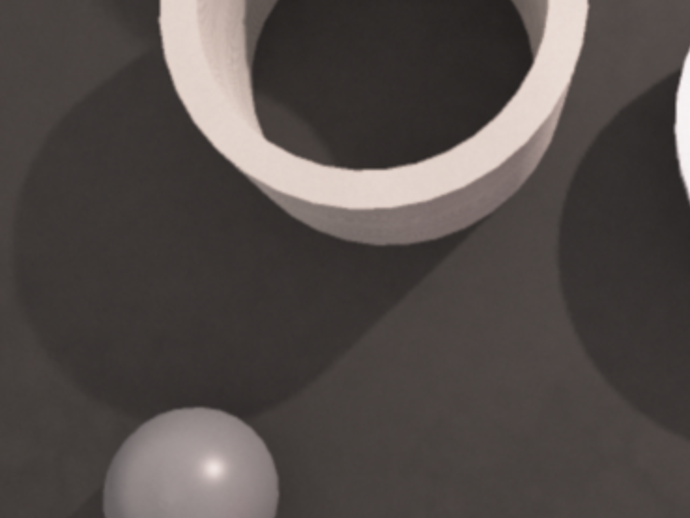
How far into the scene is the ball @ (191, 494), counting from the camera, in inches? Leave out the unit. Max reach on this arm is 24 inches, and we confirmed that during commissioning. 7.6
